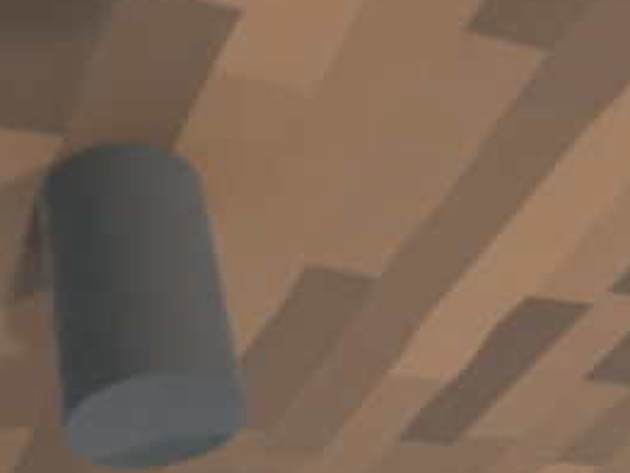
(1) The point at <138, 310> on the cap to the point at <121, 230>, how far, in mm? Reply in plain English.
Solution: I get 9 millimeters.
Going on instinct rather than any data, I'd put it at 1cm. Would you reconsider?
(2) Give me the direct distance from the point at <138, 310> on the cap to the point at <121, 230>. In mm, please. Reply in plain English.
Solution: Somewhere around 9 millimeters.
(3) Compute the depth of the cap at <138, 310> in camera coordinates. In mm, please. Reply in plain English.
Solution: Estimated at 99 millimeters.
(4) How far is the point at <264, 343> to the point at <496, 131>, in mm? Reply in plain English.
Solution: They're about 39 millimeters apart.
